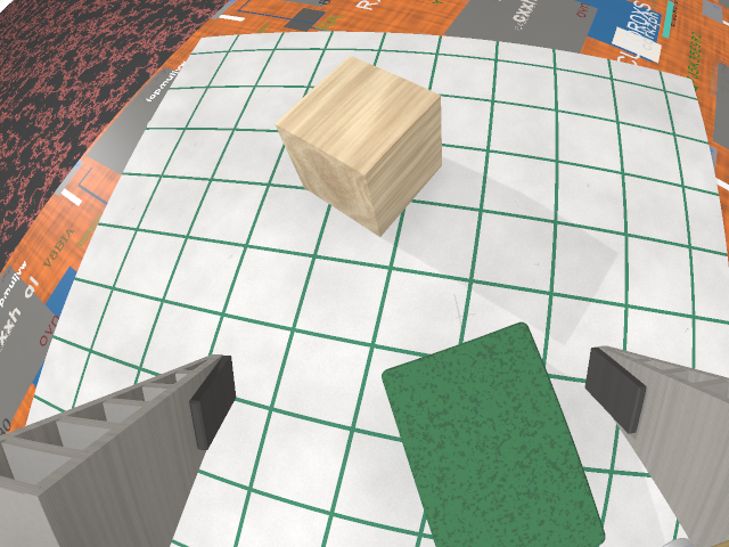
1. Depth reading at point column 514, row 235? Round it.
Its depth is about 0.23m.
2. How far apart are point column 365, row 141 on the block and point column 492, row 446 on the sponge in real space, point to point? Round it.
Approximately 0.14m.
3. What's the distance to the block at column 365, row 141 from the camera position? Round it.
Depth: 0.2m.
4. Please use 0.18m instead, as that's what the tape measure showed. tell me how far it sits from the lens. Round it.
Depth: 0.18m.
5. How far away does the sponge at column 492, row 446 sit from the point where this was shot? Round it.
0.15m from the camera.
